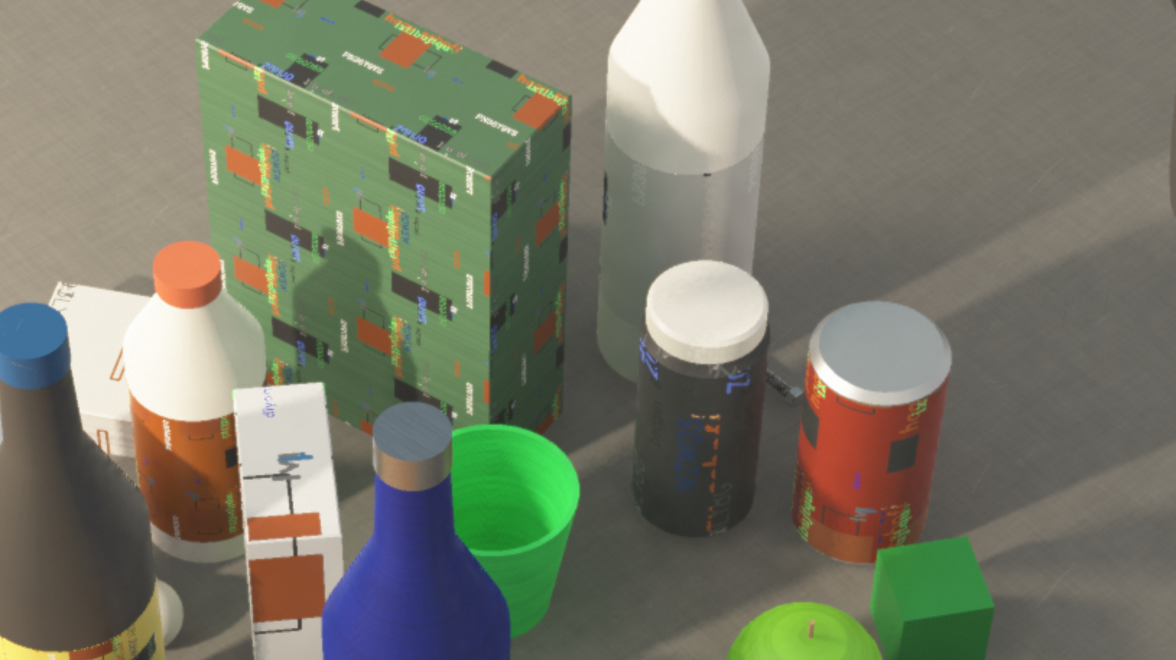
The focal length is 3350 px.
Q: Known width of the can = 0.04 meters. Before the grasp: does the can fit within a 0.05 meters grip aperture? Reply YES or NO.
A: YES
